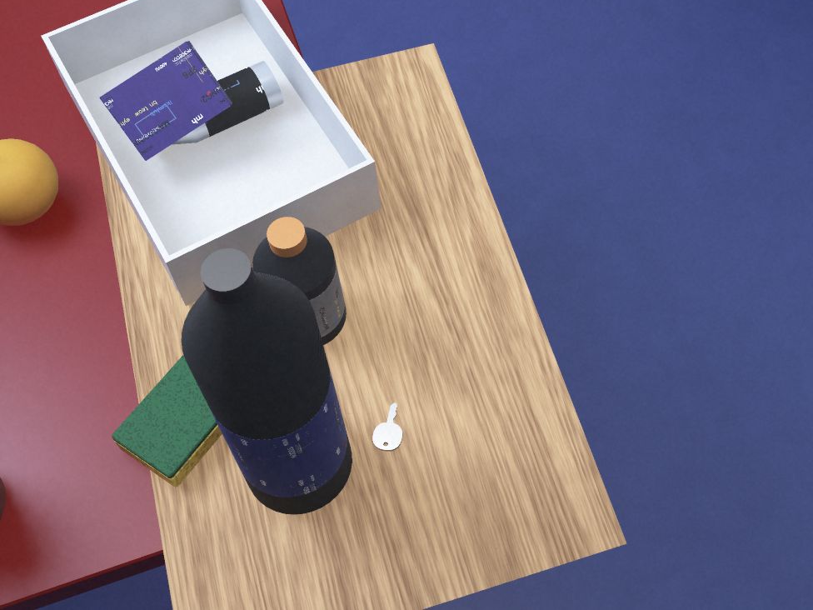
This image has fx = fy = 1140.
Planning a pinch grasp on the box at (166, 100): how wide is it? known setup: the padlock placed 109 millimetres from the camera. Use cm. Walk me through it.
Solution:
Depth ≈ 105.0 cm
Endpoints: (122, 129), (210, 72)
Size in the image = sqrt((210 - 122)^2 + (129 - 72)^2) = 105 px
Actual size = depth * size in the image / focal length = 105.0 * 105 / 1140 = 9.7 cm
